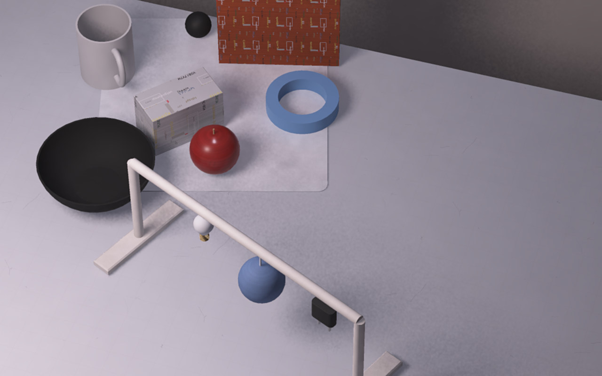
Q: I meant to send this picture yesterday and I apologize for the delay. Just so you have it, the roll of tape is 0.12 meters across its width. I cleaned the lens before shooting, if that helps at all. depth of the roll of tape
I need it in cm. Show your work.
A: Real size = 12.0 cm (from the question)
Edges: (265, 102), (338, 102)
Apparent size = 338 - 265 = 73 px
Focal length ≈ 2200 px
Distance = focal length * real size / apparent size = 2200 * 12.0 / 73 = 361.6 cm
